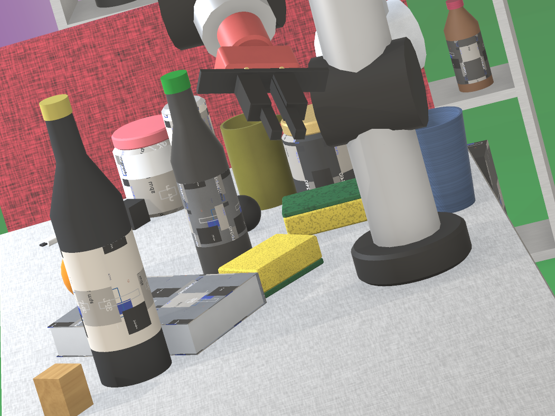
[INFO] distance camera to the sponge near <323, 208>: 3.46 m.
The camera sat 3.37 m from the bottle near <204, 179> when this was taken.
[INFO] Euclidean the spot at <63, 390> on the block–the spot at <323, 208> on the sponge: 0.48 m.
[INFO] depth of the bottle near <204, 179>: 3.37 m.
